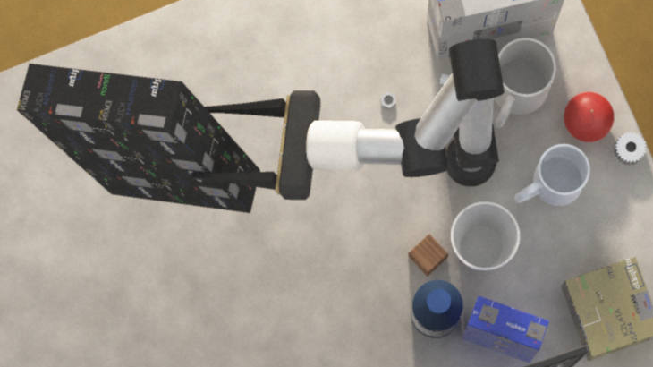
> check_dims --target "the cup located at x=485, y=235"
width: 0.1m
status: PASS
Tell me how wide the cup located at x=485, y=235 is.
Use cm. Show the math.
Physical size = 10.0 cm (given)
Answer: 10.0 cm
